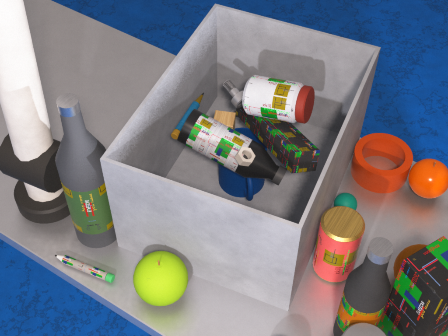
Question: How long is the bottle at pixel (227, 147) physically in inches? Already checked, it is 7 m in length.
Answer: About 7 inches, going by the photo. Is 7 m a typo?

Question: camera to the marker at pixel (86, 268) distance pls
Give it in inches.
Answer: 41.5 inches

